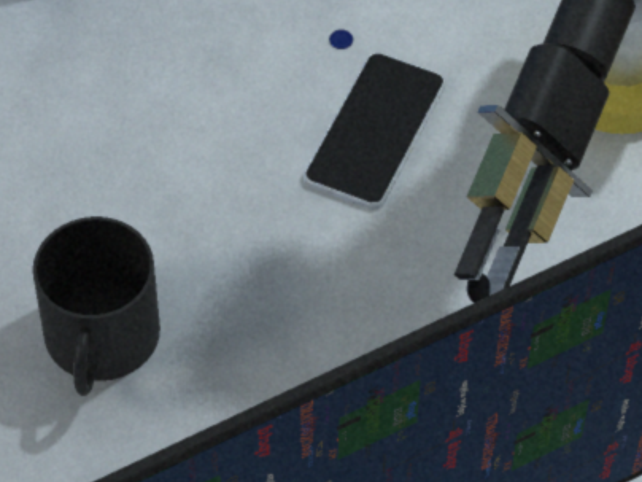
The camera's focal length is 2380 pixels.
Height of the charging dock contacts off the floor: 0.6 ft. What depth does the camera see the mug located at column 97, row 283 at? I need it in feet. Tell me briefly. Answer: About 6.2 ft from the camera.
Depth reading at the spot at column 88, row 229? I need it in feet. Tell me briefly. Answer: Its depth is about 6 ft.
